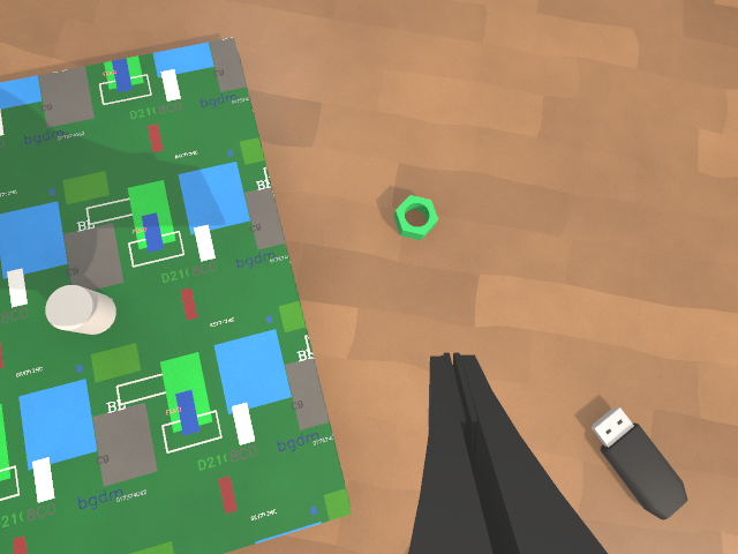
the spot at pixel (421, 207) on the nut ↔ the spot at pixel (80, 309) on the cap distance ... 0.136 m
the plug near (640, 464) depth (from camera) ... 0.188 m
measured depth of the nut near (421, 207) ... 0.207 m
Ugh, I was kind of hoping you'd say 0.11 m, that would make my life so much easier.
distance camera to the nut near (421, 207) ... 0.207 m
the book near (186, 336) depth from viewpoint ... 0.186 m
